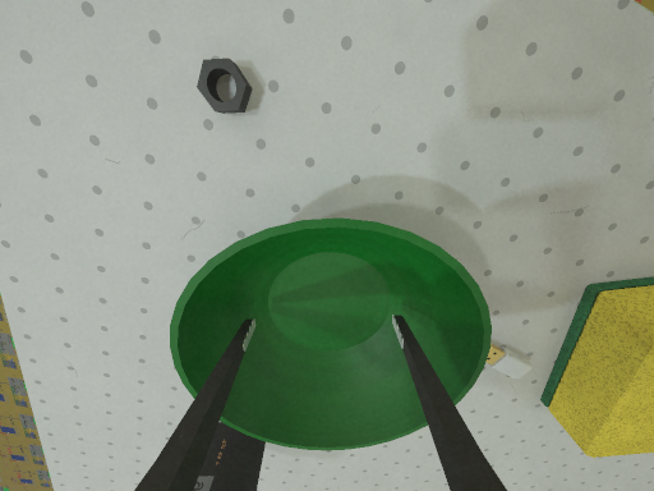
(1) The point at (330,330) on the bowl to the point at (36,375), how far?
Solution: about 8.2 inches
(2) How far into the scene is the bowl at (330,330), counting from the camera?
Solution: about 5.6 inches
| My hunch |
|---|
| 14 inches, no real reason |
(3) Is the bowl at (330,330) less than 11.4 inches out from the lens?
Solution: yes
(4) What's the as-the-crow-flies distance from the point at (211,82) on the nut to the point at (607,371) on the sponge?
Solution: about 9.6 inches
